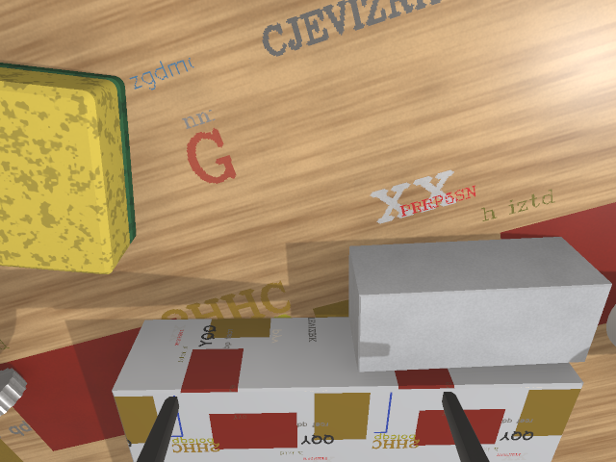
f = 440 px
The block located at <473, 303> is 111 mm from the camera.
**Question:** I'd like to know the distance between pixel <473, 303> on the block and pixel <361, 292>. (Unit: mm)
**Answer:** About 28 mm

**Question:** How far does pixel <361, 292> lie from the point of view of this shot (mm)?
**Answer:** About 111 mm

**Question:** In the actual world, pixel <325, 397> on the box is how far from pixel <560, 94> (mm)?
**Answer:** About 100 mm

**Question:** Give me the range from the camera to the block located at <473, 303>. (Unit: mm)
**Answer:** 111 mm

